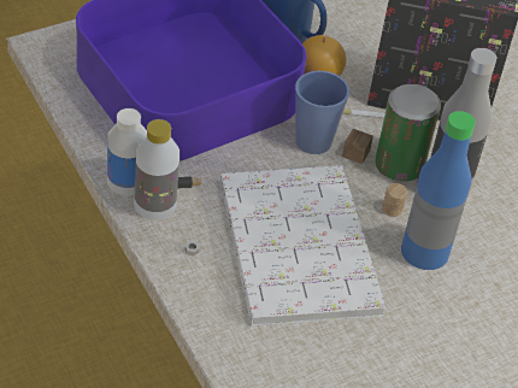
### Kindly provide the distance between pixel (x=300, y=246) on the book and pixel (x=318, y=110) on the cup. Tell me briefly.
Just about 0.19 m.

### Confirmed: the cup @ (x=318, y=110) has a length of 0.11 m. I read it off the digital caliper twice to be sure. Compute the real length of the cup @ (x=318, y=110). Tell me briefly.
0.11 m.

